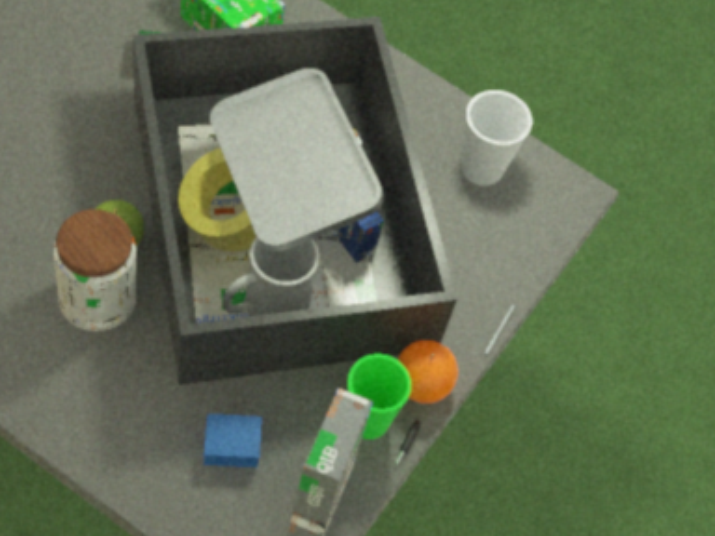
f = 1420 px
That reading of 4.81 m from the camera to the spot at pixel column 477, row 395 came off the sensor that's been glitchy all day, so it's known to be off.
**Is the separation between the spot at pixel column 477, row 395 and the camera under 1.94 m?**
nope

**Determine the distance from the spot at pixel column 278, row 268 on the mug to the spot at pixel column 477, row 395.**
~0.73 m

